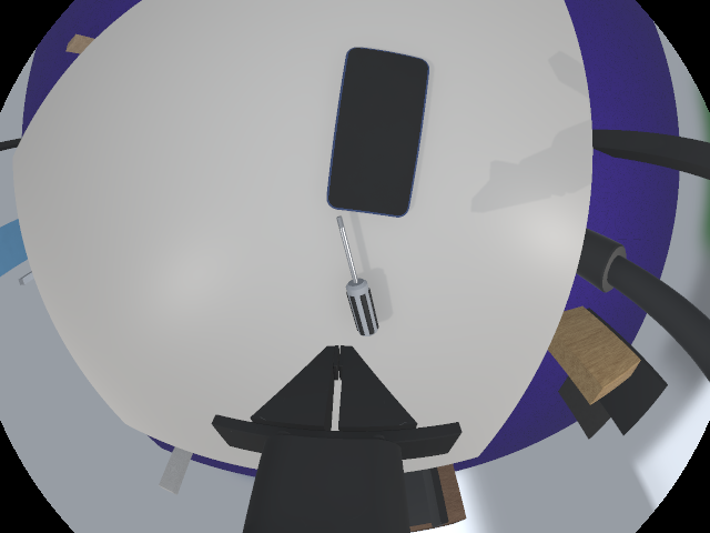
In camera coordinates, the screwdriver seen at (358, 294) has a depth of 23 cm.
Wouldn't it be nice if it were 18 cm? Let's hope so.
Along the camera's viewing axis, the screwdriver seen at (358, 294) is 23 cm out.
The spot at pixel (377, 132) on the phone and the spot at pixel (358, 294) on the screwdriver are 15 cm apart.
